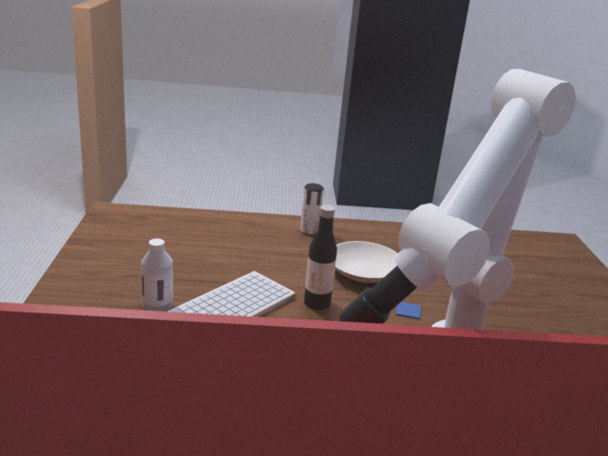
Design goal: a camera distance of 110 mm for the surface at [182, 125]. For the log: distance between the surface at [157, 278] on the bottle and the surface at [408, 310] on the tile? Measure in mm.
549

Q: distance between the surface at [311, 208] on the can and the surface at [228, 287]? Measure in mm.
378

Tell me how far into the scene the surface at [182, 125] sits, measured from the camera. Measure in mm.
4577

